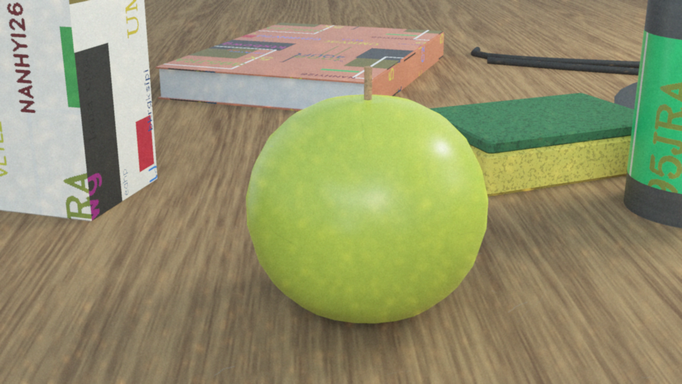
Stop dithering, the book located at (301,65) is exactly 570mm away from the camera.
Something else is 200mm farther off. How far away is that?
770mm

